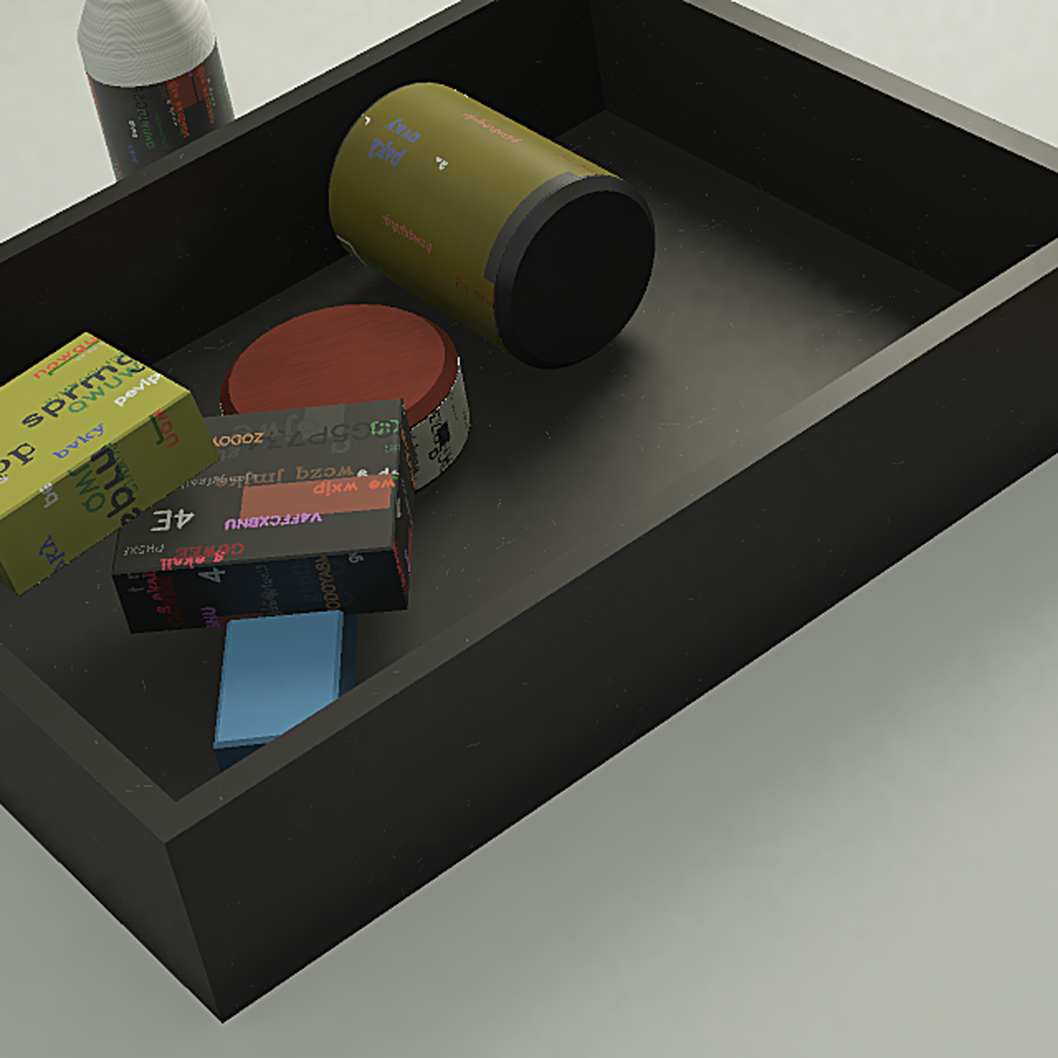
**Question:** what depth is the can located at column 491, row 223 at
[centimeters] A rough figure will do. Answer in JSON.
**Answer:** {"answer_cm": 99}

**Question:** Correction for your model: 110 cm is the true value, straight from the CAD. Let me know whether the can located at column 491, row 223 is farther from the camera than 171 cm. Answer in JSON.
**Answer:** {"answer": false}

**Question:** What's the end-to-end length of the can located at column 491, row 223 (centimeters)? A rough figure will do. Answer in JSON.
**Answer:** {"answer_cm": 14}

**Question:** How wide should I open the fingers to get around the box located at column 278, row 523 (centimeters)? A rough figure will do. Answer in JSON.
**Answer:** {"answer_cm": 10}

